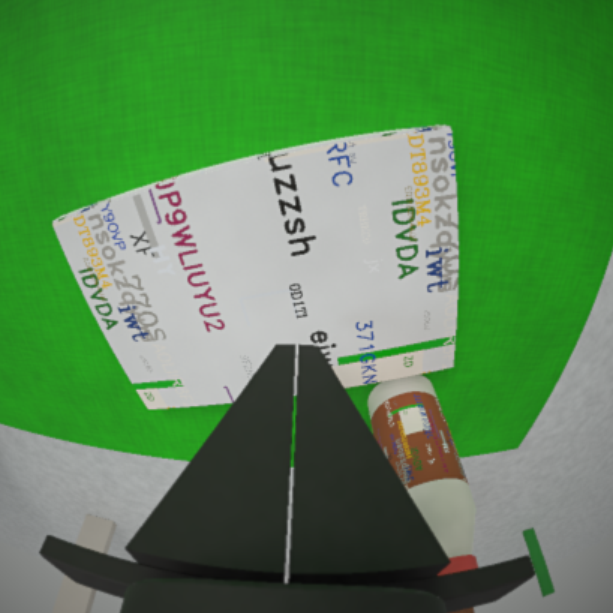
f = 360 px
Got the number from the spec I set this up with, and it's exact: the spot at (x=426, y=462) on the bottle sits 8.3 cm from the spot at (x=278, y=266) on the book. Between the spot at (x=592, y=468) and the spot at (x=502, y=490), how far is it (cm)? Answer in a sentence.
It comes to 57.1 cm.

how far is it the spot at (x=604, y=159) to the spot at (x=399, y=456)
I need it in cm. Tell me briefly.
14 cm

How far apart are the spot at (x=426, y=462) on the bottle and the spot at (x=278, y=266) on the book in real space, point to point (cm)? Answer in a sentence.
That's given as 8.3 cm.

